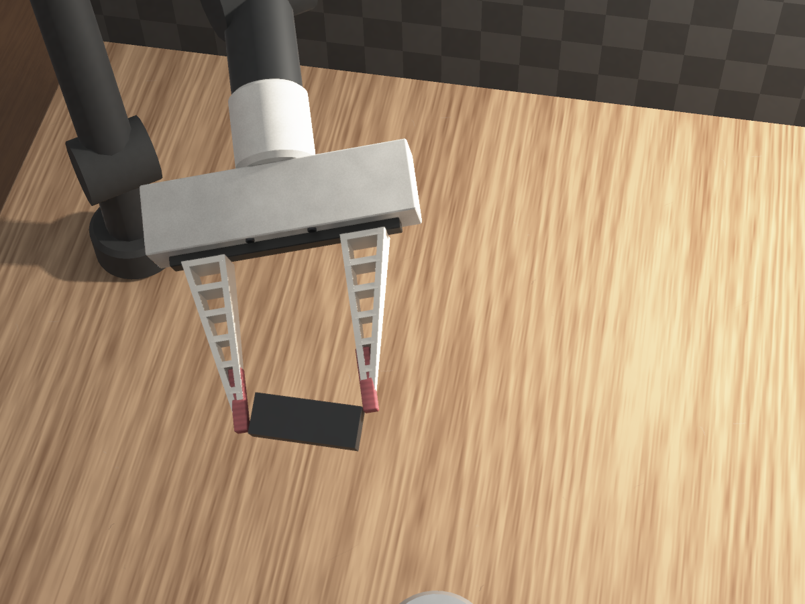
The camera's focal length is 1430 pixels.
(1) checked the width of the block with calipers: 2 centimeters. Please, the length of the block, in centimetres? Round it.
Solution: 5 centimeters.
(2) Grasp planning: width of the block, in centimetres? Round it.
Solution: 2 centimeters.
